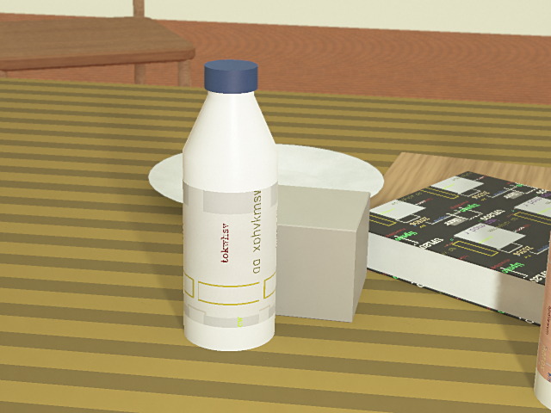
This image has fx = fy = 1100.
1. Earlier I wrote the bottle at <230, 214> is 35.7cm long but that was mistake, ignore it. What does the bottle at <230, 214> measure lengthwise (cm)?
16.8 centimetres.
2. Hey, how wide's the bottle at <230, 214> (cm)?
5.4 centimetres.
